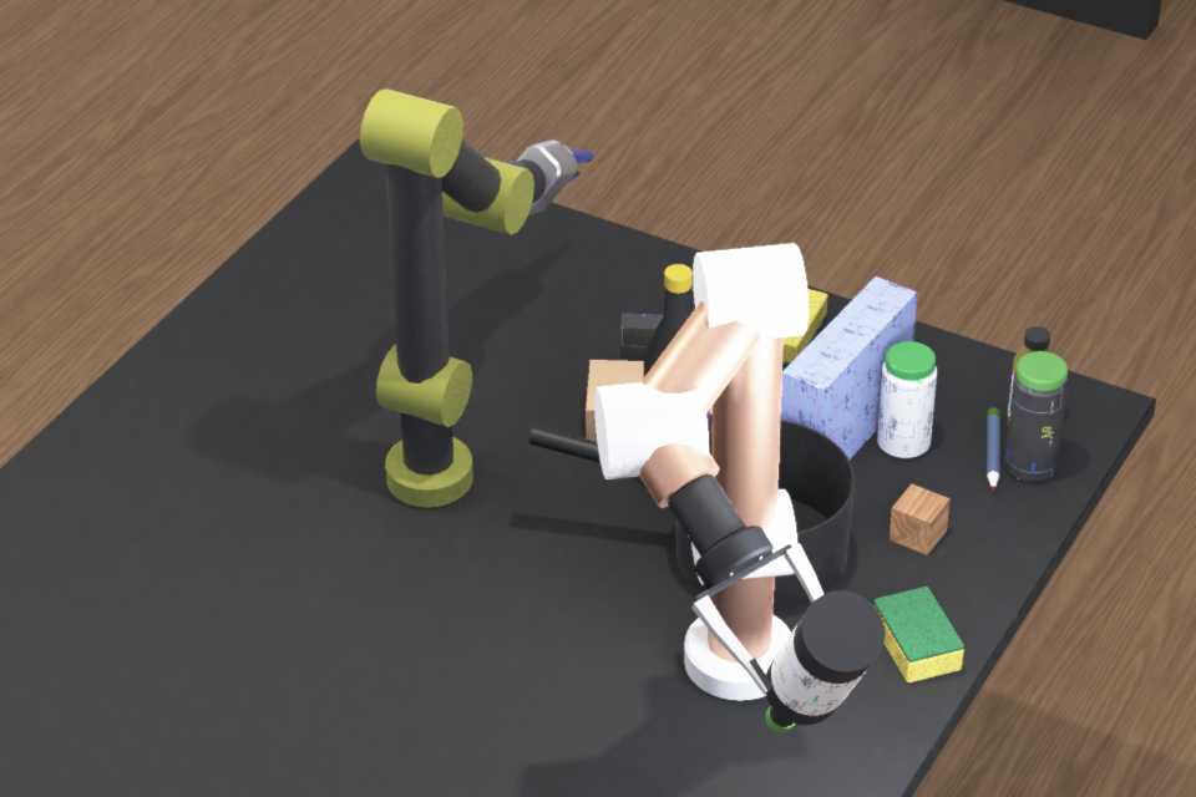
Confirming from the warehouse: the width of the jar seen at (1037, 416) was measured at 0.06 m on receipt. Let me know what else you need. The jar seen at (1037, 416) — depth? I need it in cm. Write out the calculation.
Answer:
Actual size: about 6.0 cm (as stated)
Opposite edges: (1010, 413), (1063, 420)
Size in pixels = sqrt((1063 - 1010)^2 + (420 - 413)^2) = 53 px
Focal length: about 2880 px
Depth = focal length * actual size / size in pixels = 2880 * 6.0 / 53 = 326.0 cm
